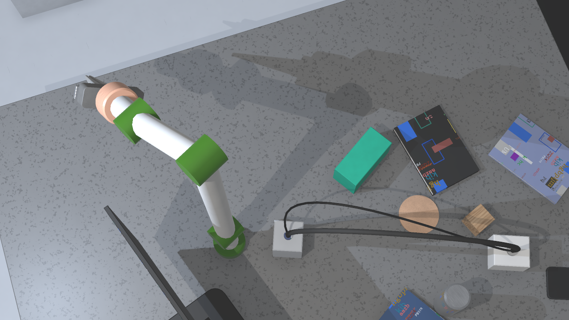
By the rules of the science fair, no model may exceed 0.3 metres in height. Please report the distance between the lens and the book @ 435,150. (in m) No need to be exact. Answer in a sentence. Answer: The camera is 1.9 metres from the book @ 435,150.
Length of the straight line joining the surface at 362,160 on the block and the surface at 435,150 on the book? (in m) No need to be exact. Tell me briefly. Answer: About 0.2 metres.
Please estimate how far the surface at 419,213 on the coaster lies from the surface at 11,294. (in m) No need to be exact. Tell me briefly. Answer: 1.5 metres or so.
